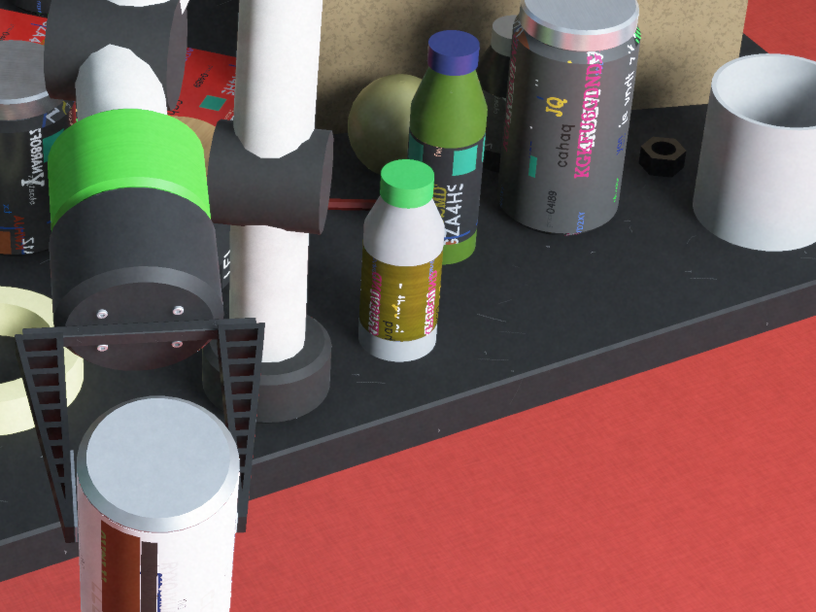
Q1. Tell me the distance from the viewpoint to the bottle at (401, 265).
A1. 1.34 m

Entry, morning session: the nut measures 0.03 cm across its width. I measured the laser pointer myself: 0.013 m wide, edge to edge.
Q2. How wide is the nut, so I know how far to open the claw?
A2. About 0.03 m, going by the photo. Is 0.03 cm a typo?

